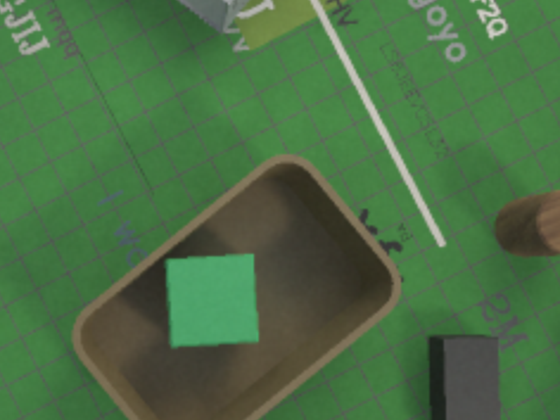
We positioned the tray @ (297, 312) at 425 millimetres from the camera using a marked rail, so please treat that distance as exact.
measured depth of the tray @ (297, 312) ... 425 millimetres
